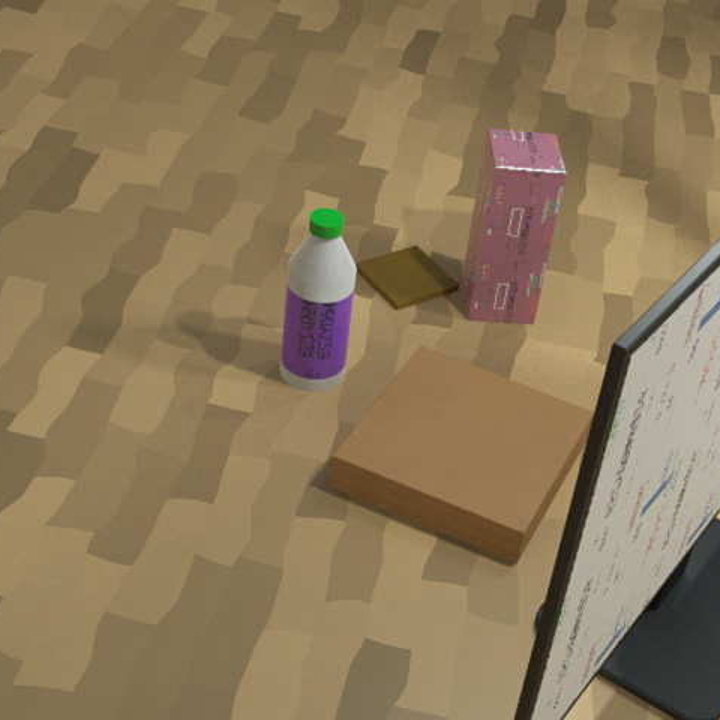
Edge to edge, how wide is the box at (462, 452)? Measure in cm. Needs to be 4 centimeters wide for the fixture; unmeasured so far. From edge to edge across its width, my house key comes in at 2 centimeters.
about 18 centimeters

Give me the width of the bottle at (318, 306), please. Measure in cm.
about 6 centimeters

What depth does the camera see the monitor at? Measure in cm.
about 97 centimeters

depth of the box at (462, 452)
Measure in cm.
about 123 centimeters

